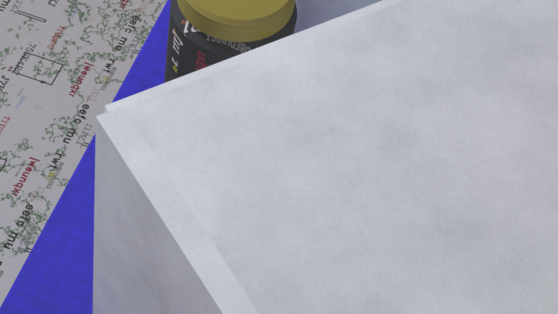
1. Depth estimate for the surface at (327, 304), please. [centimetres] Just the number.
44.4
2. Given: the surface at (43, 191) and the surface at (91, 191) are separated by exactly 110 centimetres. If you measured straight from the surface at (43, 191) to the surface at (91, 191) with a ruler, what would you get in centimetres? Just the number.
110
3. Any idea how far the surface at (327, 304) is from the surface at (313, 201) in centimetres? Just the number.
4.8
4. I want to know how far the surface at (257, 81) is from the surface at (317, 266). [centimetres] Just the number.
9.5
